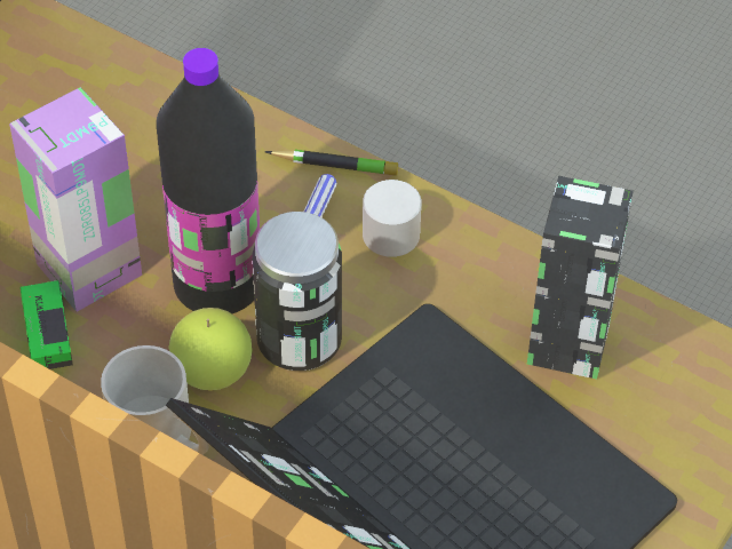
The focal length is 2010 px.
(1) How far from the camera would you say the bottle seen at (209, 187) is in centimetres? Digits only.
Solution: 180.4
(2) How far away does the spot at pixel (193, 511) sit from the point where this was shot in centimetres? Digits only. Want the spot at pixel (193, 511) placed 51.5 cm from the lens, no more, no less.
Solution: 117.1
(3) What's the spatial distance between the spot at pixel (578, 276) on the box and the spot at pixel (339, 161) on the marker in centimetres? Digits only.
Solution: 36.1
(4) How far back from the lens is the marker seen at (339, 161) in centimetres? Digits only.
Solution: 206.5
